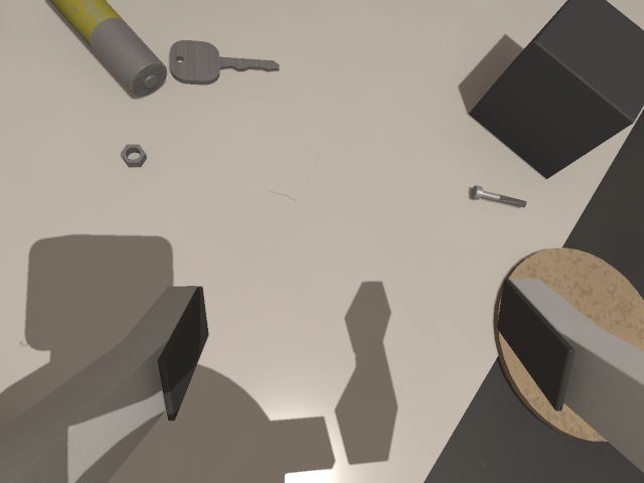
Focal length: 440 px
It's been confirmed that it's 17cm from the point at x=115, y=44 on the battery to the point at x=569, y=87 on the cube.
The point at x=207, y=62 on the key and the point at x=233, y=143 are 3.7cm apart.
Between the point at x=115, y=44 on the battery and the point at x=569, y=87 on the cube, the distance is 17cm.
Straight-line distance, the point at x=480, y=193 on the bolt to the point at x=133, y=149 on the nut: 14cm.
